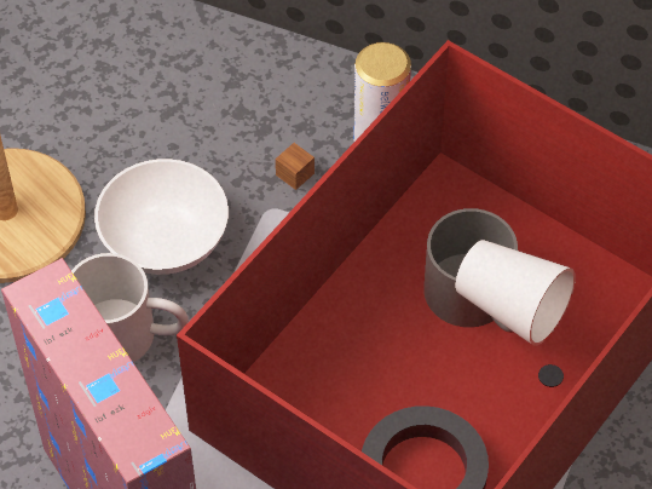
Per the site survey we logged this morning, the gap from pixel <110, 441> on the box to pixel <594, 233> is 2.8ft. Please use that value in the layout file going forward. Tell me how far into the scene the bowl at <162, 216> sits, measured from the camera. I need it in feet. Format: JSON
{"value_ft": 8.7}
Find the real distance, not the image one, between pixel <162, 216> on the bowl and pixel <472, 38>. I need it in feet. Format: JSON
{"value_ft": 2}
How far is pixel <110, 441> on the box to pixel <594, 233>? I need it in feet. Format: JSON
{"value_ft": 2.8}
